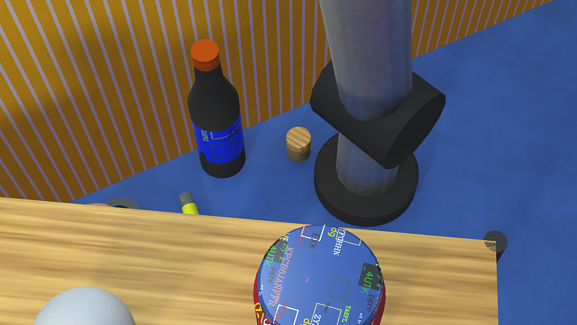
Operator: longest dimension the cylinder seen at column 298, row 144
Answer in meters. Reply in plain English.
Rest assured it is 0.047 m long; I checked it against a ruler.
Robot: It's 0.047 m long.
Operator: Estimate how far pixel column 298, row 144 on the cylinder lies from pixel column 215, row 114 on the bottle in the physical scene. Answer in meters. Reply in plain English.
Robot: Straight line: 0.144 m.
